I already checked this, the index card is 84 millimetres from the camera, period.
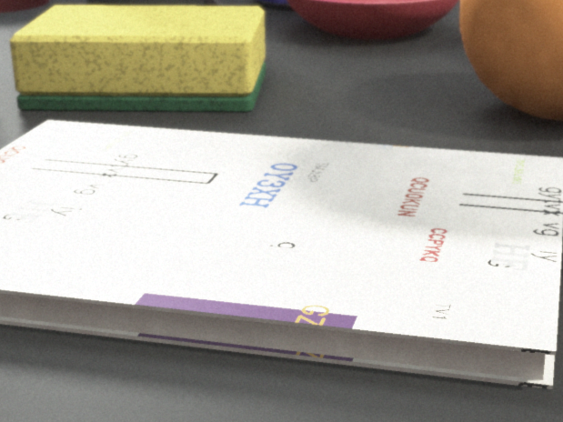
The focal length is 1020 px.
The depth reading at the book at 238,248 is 254 millimetres.
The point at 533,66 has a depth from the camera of 341 millimetres.
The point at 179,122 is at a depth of 380 millimetres.
